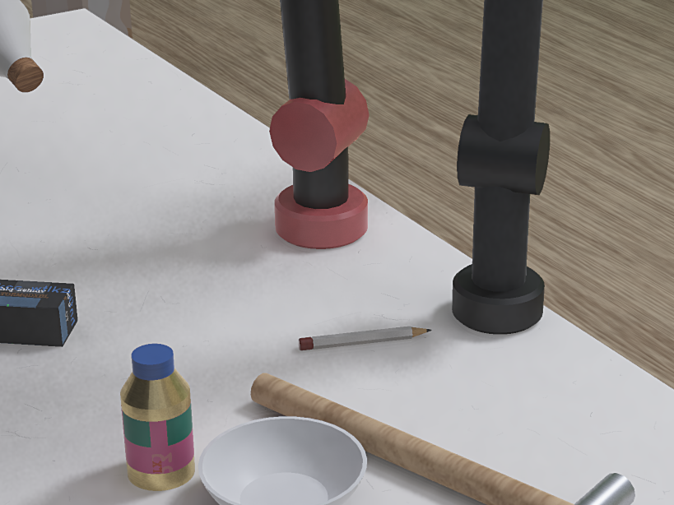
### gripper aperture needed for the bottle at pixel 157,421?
4.9 cm

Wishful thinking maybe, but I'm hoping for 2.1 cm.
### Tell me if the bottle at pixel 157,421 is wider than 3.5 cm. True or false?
true

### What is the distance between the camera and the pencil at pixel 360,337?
135.1 cm

